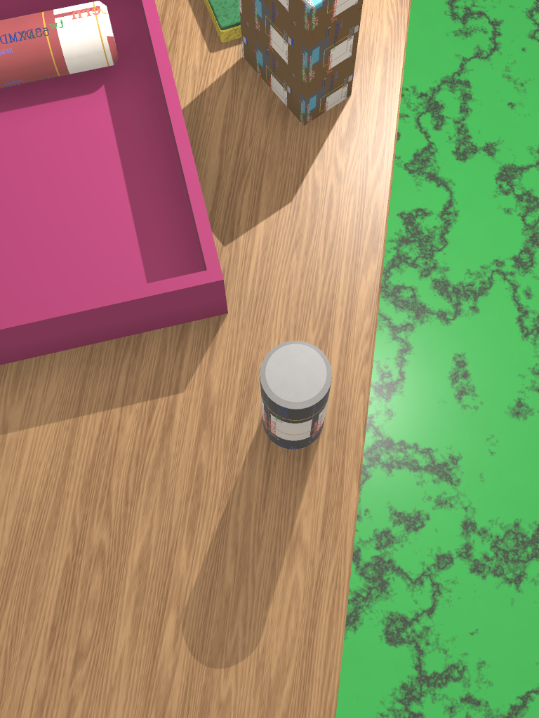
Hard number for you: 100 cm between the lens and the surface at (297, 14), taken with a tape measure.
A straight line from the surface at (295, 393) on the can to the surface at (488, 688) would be 126.5 cm long.
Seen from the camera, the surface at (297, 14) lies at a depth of 100 cm.
